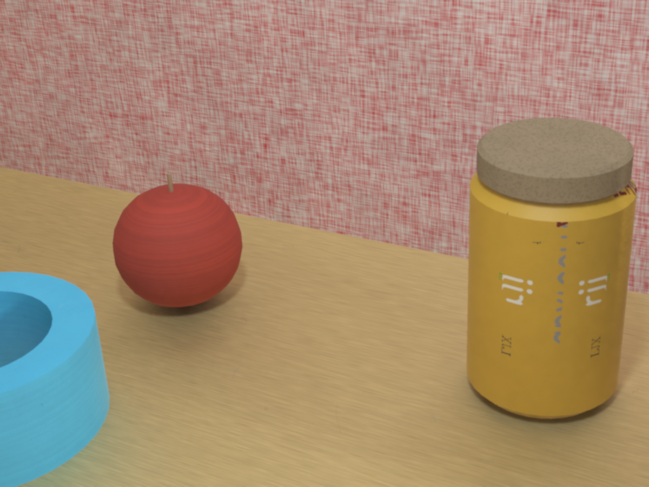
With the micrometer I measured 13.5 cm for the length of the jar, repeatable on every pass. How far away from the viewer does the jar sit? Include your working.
Real span = 13.5 cm, as given
Edge pixels: (549, 418), (554, 117)
Span in the image = √((554 − 549)² + (418 − 117)²) = 301 px
Focal length ≈ 1030 px
Depth = focal length × real span ÷ span in the image = 1030 × 13.5 ÷ 301 = 46.2 cm
